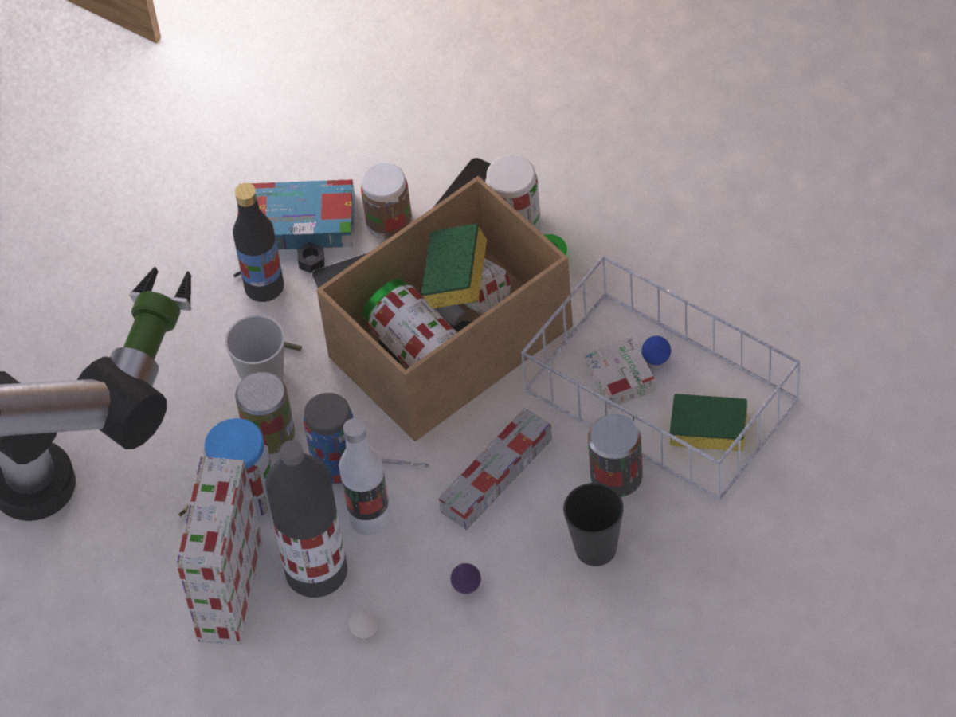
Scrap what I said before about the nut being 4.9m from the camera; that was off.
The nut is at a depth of 4.8m.
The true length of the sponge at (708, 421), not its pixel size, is 0.1m.
